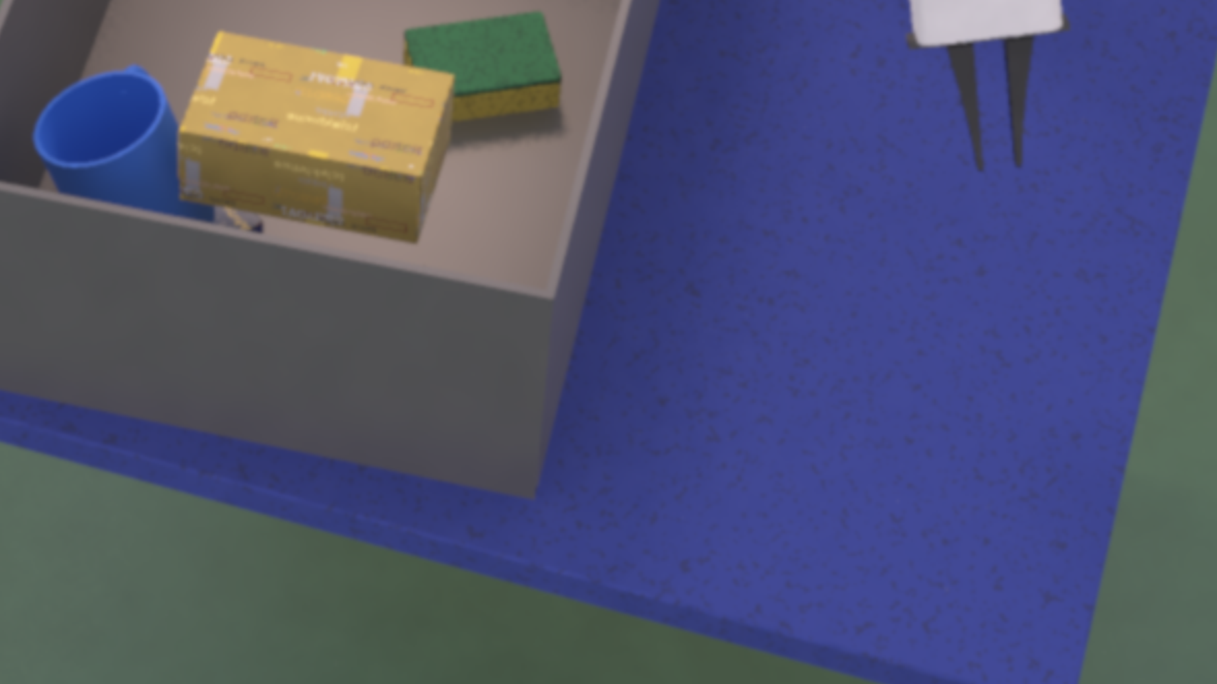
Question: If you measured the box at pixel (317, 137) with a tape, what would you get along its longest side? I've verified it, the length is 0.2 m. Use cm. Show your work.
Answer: True size = 20.0 cm (your figure)
No estimate is needed, so the answer is 20.0 cm.
